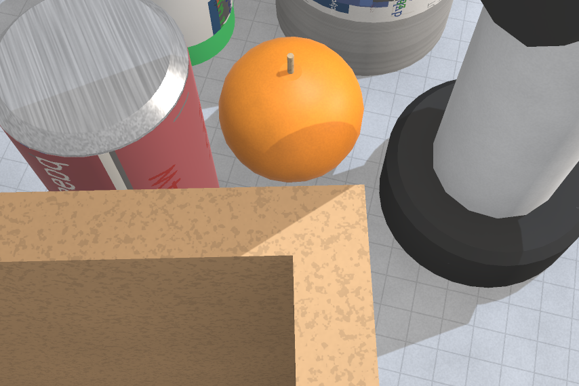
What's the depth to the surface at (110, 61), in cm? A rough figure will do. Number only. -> 18
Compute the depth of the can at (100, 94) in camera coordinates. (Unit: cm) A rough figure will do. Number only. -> 17
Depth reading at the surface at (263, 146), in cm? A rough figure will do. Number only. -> 27
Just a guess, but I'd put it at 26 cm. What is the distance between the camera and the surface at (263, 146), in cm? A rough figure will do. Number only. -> 27
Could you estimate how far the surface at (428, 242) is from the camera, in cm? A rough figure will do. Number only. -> 27
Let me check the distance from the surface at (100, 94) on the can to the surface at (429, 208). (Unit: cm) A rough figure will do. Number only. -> 14
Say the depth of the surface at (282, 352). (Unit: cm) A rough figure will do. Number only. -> 18
